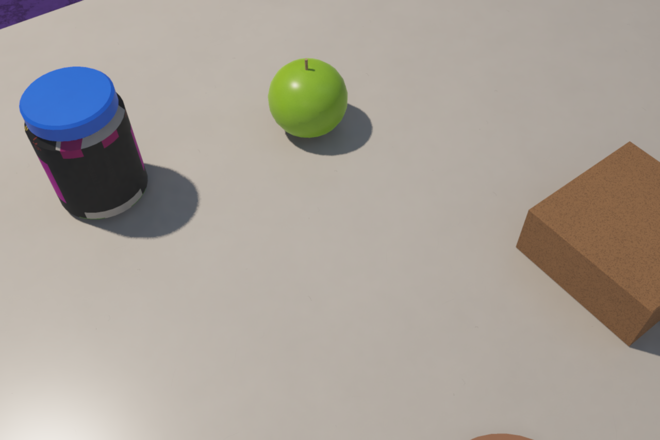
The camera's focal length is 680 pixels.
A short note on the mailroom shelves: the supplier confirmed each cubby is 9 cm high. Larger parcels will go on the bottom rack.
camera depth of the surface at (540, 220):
48 cm.
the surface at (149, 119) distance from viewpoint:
61 cm.
